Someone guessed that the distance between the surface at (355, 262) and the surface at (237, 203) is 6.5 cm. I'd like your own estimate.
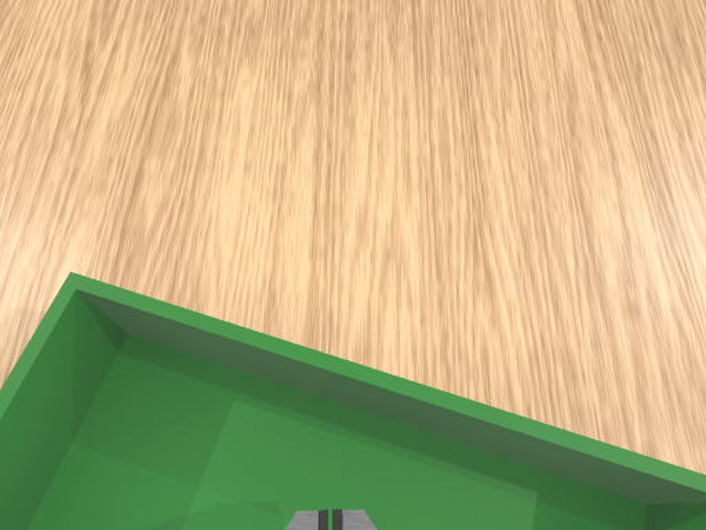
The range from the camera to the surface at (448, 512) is 16.2 cm.
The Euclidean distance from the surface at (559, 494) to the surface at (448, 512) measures 3.5 cm.
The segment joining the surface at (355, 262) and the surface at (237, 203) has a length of 5.2 cm.
